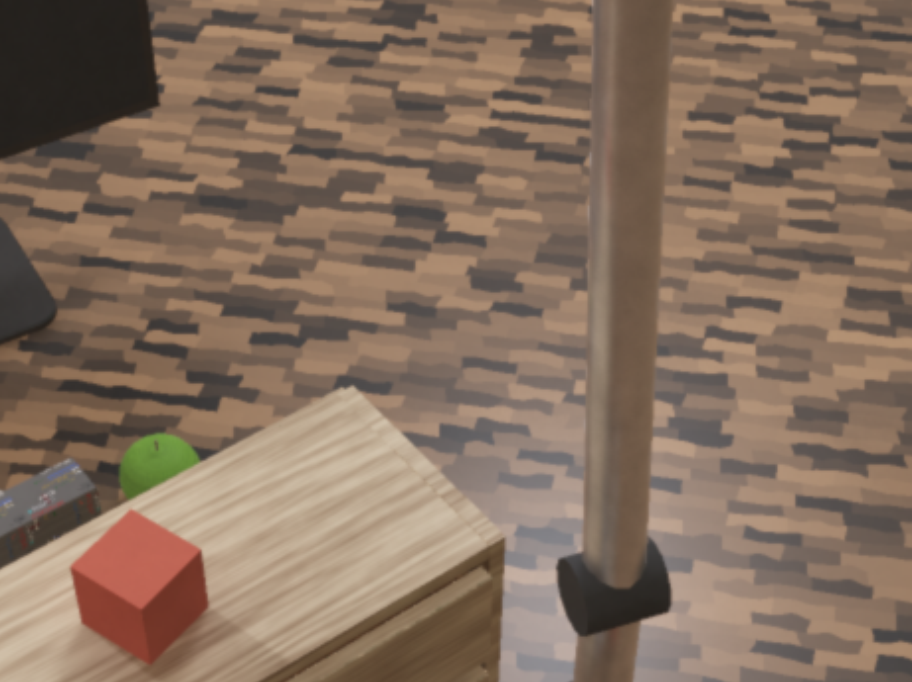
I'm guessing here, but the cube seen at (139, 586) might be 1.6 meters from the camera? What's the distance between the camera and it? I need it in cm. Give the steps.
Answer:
Real span ≈ 7.8 cm
Opposite edges: (95, 629), (185, 540)
Span in the image = √((185 − 95)² + (629 − 540)²) = 127 px
Focal length ≈ 2080 px
Depth = focal length × real span ÷ span in the image = 2080 × 7.8 ÷ 127 = 127.7 cm
